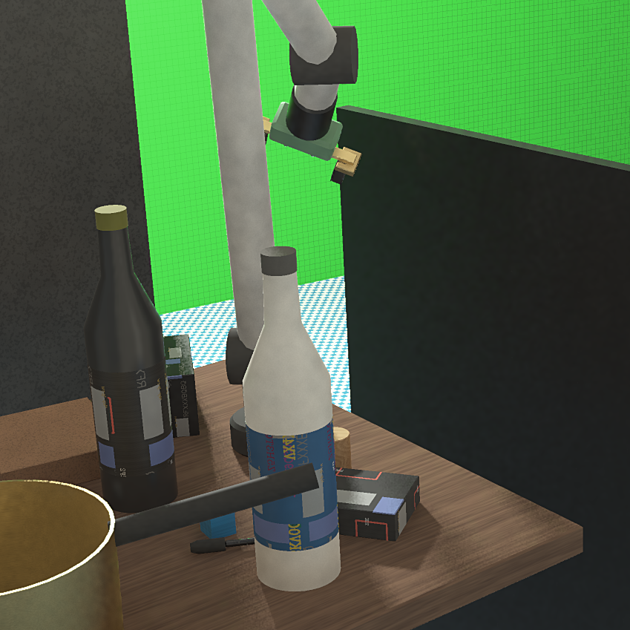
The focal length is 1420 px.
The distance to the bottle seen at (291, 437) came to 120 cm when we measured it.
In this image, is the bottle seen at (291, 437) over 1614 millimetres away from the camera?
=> no
